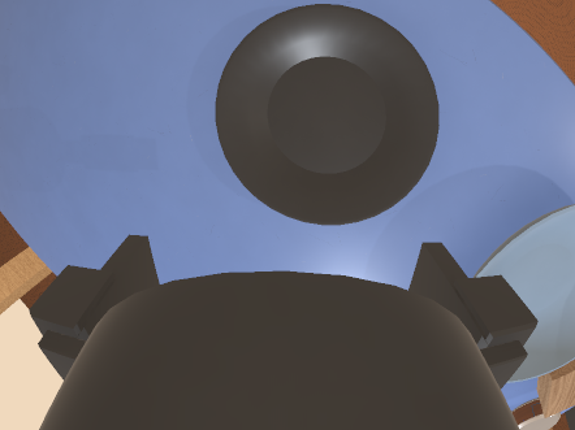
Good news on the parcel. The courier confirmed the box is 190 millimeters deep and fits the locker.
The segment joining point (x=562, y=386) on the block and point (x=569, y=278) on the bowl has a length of 130 millimeters.
